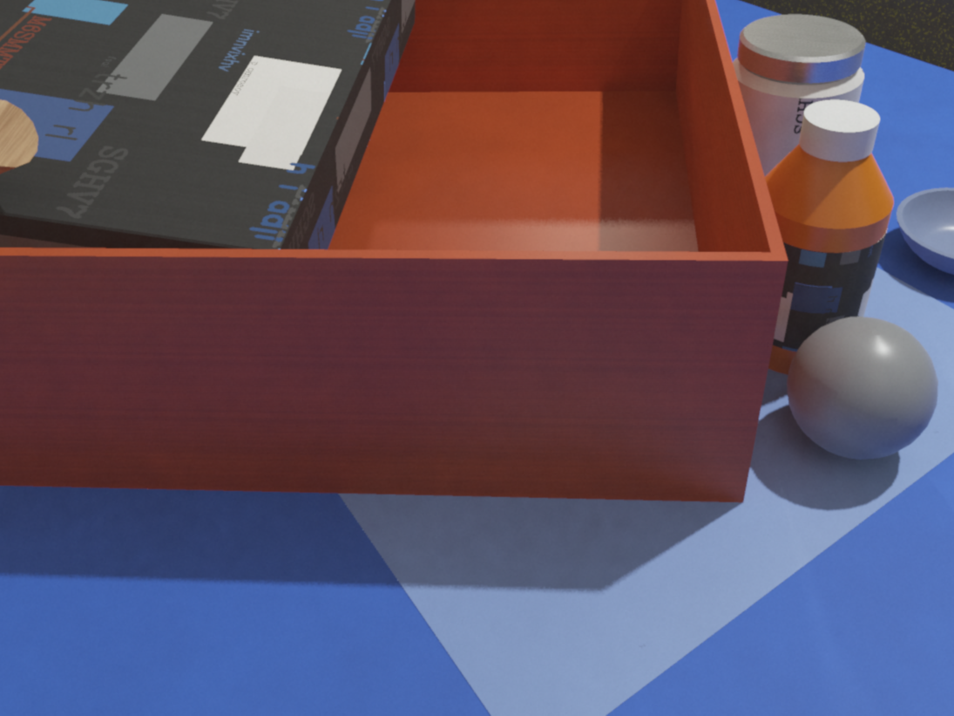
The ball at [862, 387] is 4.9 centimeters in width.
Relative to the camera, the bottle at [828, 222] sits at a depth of 30 centimeters.
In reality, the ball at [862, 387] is 4.9 centimeters wide.
